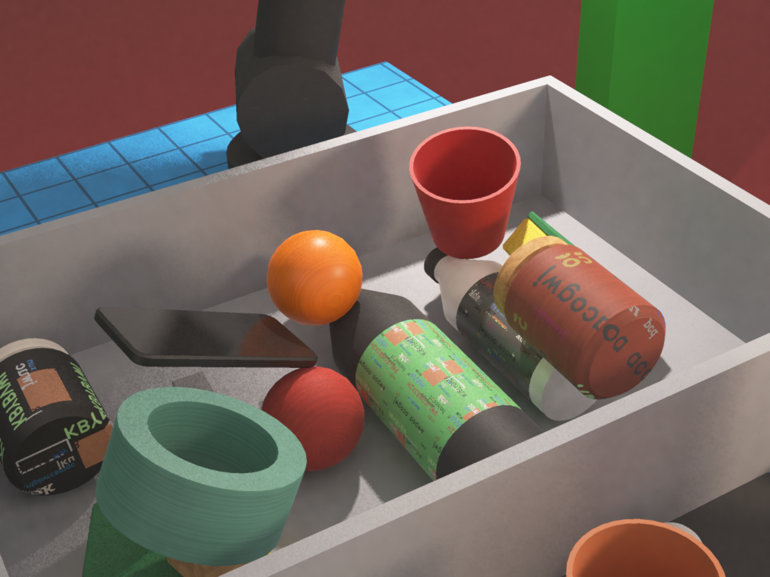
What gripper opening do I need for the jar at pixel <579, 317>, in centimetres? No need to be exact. My estimate is 7 cm.
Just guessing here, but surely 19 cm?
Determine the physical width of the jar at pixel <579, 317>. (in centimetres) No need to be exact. My estimate is 7 cm.
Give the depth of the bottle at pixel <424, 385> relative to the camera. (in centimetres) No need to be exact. Its depth is about 76 cm.
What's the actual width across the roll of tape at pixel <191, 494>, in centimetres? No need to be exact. Approximately 11 cm.
